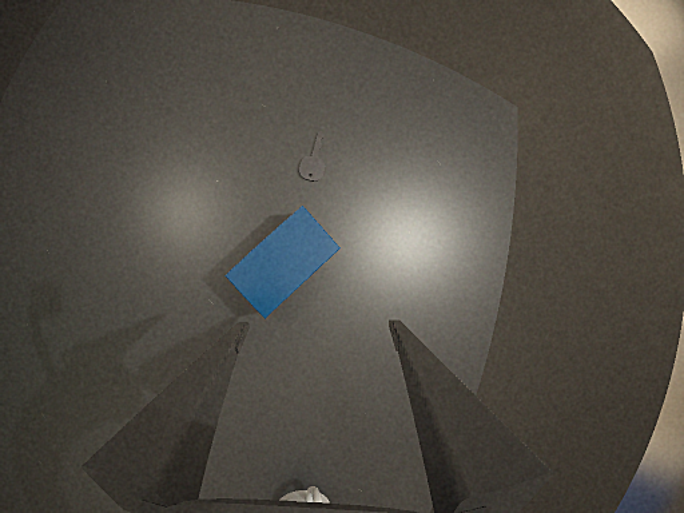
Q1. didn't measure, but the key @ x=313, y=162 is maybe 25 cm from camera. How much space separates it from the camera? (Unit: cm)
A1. 33 cm.

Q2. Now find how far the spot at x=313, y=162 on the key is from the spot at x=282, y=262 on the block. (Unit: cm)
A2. 12 cm.

